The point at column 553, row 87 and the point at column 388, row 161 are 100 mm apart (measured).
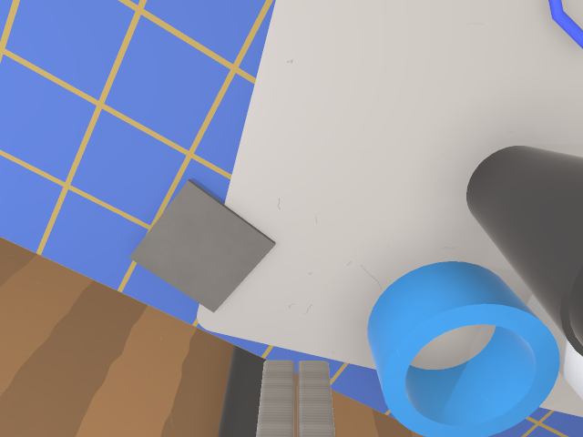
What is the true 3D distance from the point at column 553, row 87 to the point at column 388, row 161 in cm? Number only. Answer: 10
